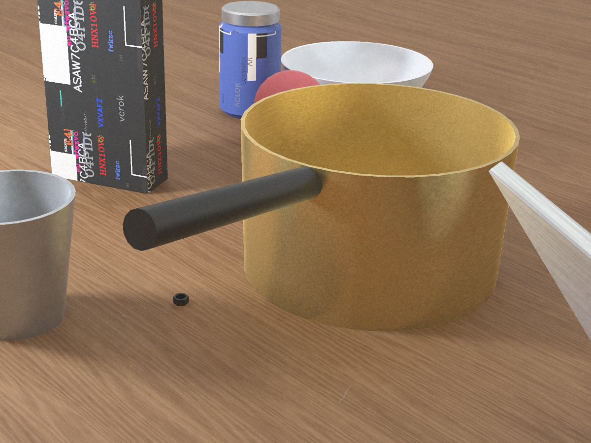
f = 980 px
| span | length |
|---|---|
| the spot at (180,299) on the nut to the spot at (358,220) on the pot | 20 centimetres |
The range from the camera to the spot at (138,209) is 67 centimetres.
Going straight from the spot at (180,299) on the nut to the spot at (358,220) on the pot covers 20 centimetres.
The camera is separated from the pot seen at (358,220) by 87 centimetres.
